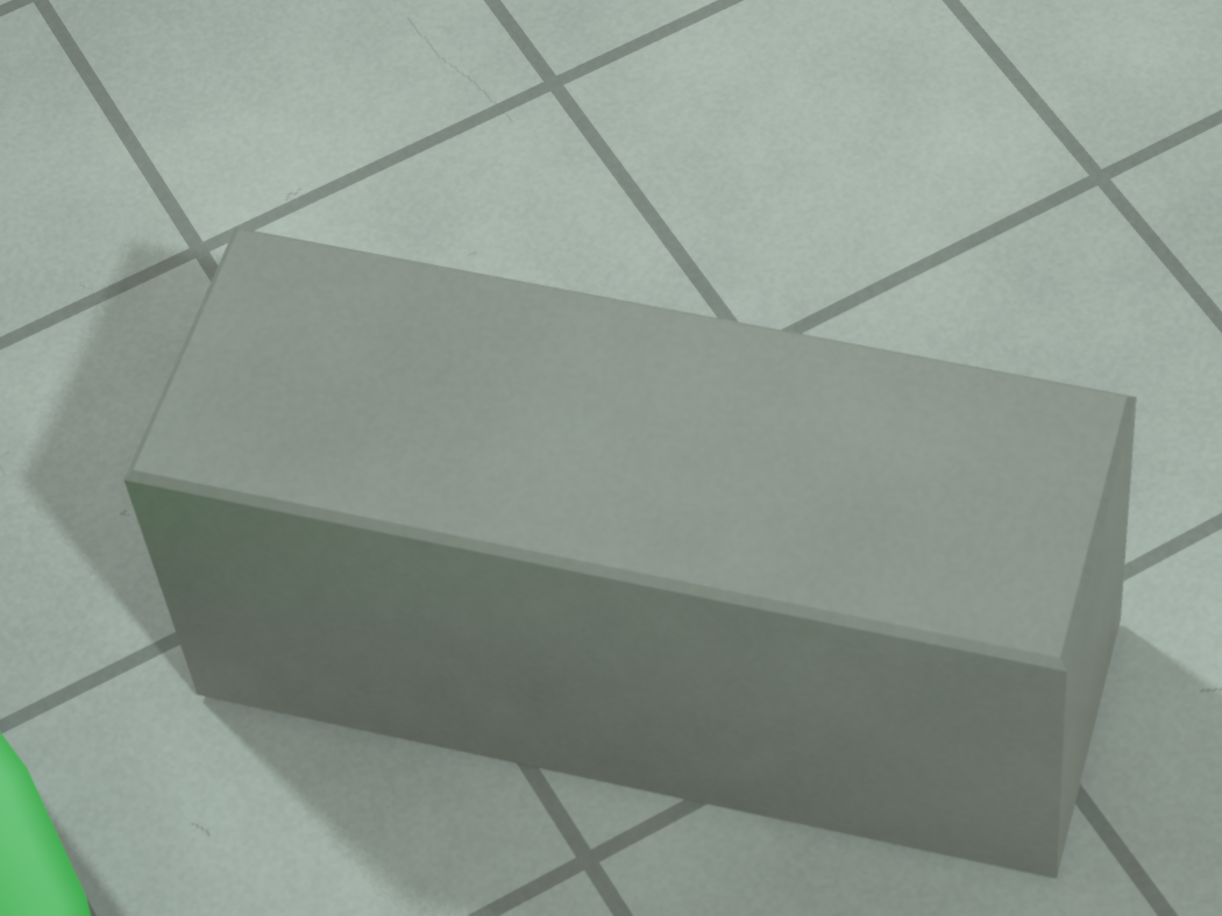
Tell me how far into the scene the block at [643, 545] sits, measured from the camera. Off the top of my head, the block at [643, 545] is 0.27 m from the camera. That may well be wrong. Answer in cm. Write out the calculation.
True span ≈ 10.1 cm
Opposite edges: (144, 434), (1114, 641)
Span in the image = √((1114 − 144)² + (641 − 434)²) = 992 px
Focal length ≈ 3570 px
Distance from the camera = focal length × true span / span in the image = 3570 × 10.1 / 992 = 36.3 cm
